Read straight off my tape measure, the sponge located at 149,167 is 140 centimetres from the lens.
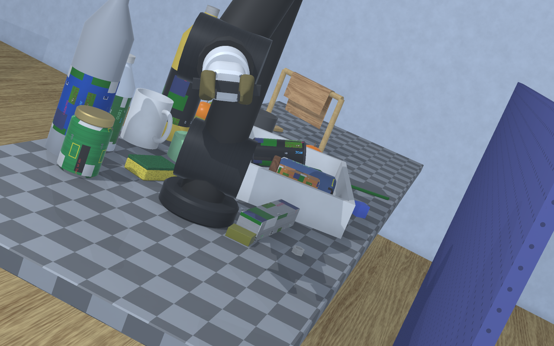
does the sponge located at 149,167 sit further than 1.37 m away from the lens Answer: yes
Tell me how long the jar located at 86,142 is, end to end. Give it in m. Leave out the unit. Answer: 0.12
